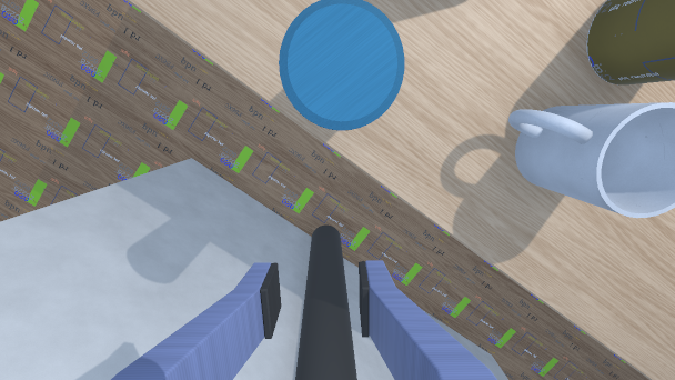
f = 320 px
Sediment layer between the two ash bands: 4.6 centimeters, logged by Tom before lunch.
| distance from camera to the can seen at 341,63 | 12.8 centimeters |
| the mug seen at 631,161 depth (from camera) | 24.1 centimeters |
